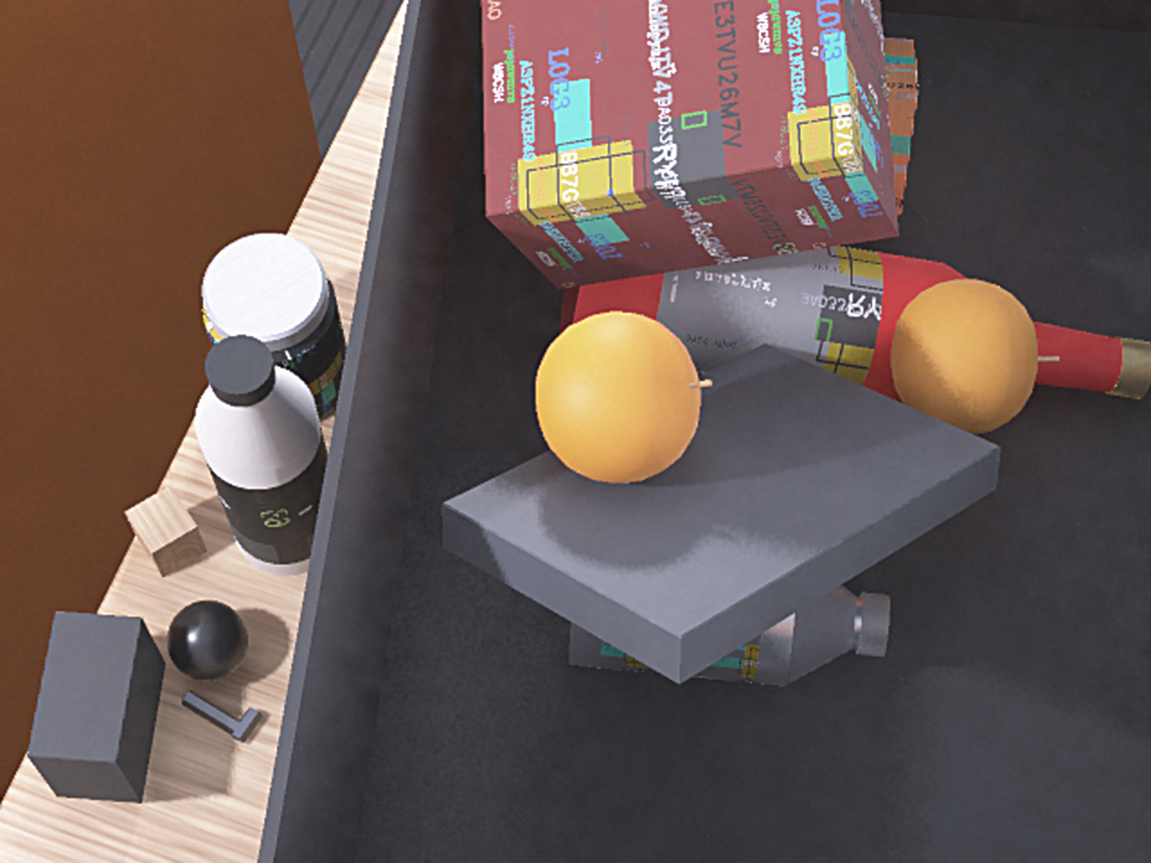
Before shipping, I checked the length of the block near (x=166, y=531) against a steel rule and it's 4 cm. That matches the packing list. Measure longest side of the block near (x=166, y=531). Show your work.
Actual size = 4.0 cm, as given
Answer: 4.0 cm
